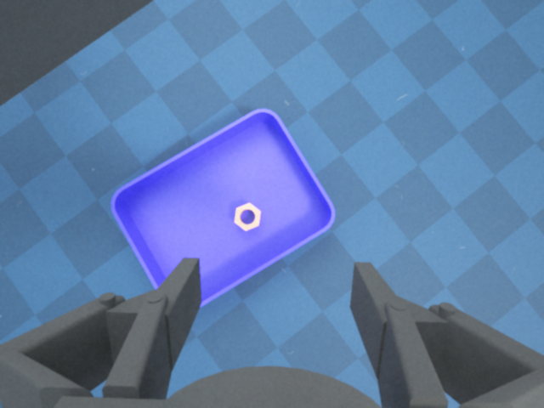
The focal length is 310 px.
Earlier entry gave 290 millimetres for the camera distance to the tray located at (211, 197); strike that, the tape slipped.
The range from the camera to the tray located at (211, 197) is 254 millimetres.
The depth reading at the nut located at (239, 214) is 242 millimetres.
